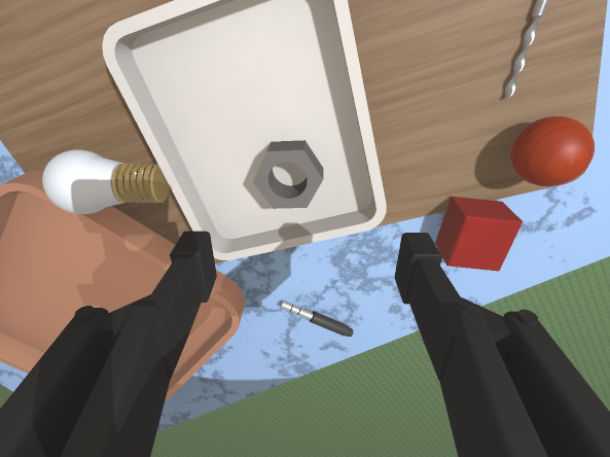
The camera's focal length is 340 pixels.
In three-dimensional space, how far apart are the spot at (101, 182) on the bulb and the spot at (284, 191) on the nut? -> 11.2 centimetres
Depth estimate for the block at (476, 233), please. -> 21.6 centimetres
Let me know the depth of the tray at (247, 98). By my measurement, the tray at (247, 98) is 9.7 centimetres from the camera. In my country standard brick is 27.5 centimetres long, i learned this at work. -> 9.7 centimetres
